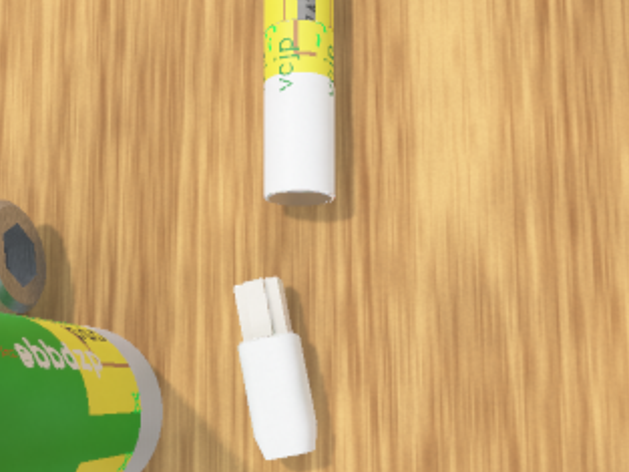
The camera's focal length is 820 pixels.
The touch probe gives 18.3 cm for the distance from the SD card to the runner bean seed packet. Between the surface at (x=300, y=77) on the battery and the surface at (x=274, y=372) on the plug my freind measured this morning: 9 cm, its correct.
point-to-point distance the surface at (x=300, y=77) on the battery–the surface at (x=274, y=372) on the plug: 9 cm
